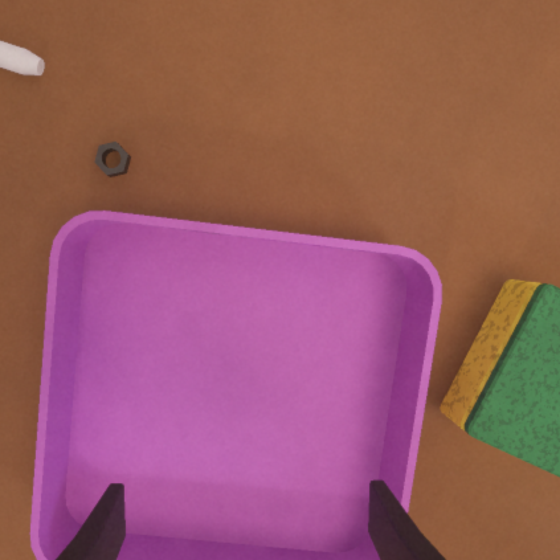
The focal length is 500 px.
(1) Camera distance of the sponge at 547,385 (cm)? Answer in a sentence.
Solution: I'd say 20.8 centimeters.
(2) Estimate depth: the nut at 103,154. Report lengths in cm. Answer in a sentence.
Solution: I'd say 21.3 centimeters.
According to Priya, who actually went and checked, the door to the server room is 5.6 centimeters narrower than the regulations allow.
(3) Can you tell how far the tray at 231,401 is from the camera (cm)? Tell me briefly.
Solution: Roughly 22.7 centimeters.
